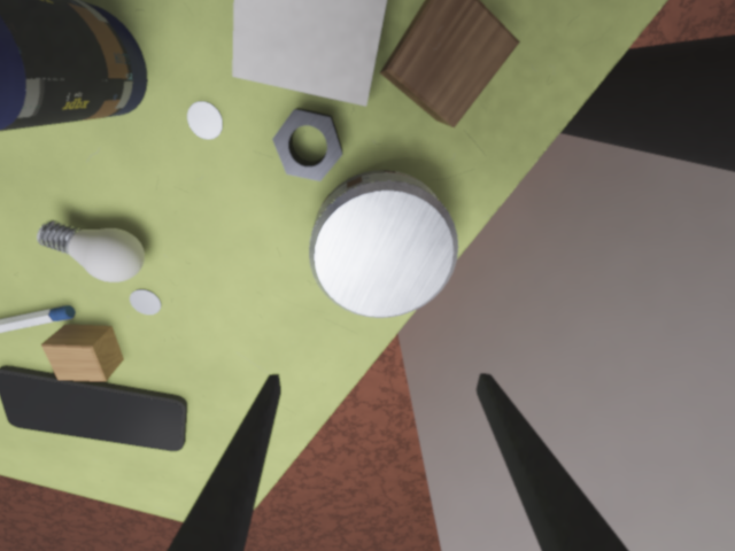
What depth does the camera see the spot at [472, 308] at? It's roughly 77.9 cm from the lens.
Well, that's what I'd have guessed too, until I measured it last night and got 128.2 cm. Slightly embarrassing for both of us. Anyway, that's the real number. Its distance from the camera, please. According to the information above, 128.2 cm.
